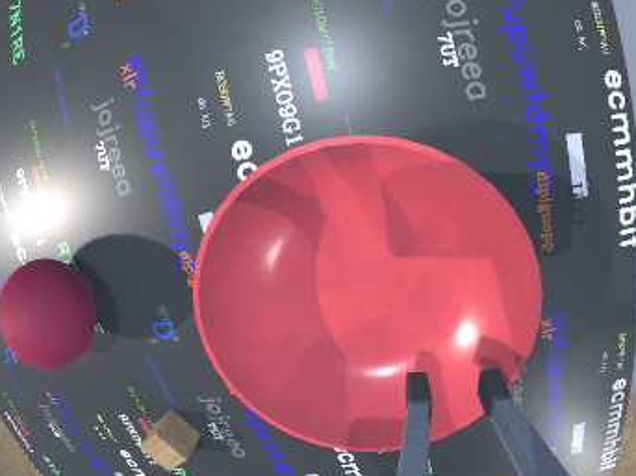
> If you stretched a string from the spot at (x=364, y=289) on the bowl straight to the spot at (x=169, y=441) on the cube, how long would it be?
16.8 cm
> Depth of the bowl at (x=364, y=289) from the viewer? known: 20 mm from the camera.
About 20 cm, going by the photo. Is 20 mm a typo?
